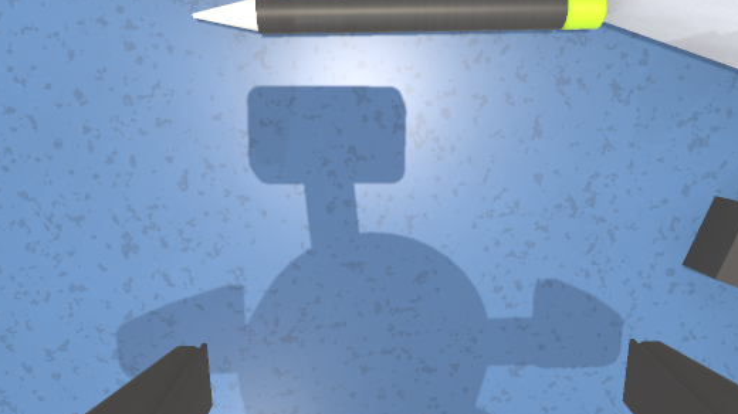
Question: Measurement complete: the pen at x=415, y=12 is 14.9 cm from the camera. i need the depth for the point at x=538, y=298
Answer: 17.7 cm.

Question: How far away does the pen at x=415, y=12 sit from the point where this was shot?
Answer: 14.9 cm.

